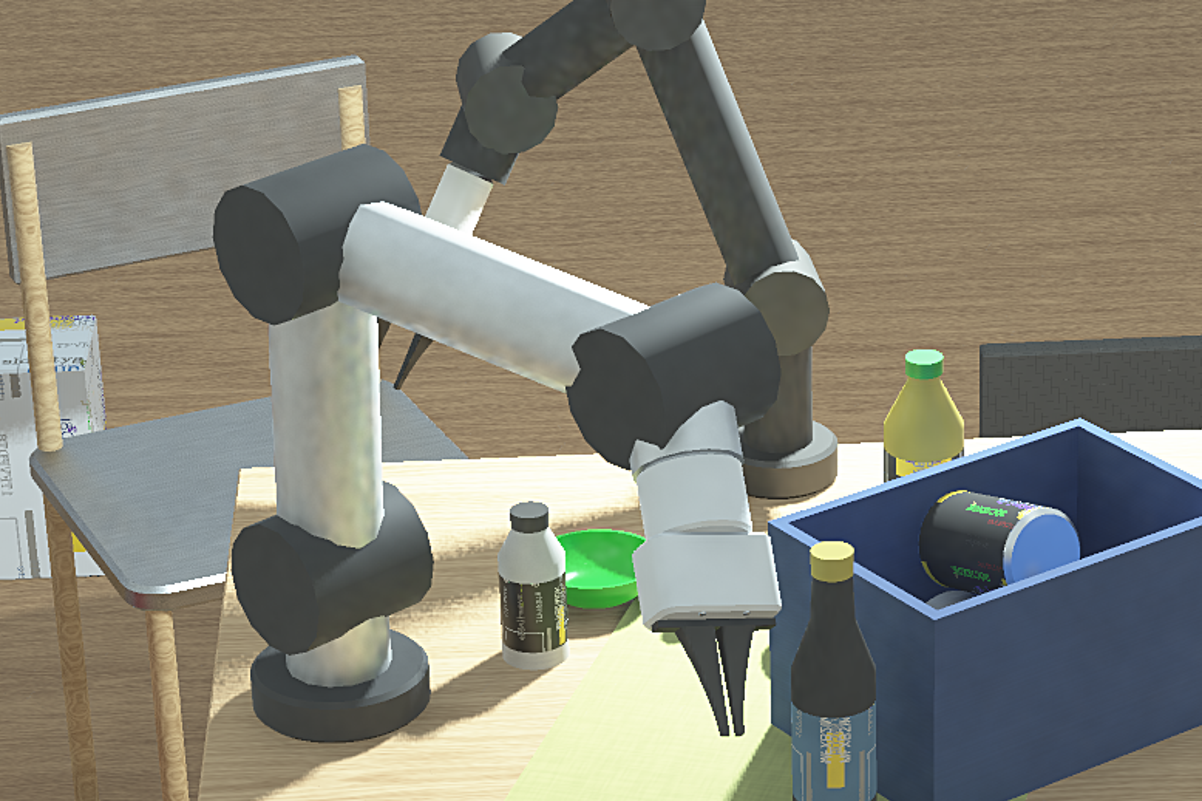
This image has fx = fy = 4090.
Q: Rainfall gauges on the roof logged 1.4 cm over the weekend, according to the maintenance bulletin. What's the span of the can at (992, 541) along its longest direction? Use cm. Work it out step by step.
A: Depth ~ 305.7 cm
Opposite edges: (919, 532), (1072, 562)
Apparent size = sqrt((1072 - 919)**2 + (562 - 532)**2) = 156 px
Actual size = depth * apparent size / focal length = 305.7 * 156 / 4090 = 11.7 cm
